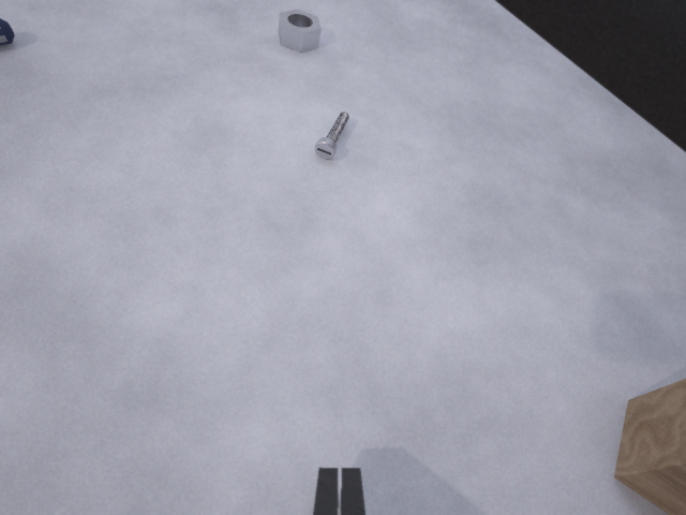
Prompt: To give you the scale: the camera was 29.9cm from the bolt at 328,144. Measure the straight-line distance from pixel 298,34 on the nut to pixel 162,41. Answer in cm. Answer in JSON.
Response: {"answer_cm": 11.5}

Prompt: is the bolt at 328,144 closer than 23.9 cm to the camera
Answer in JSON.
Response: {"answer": false}

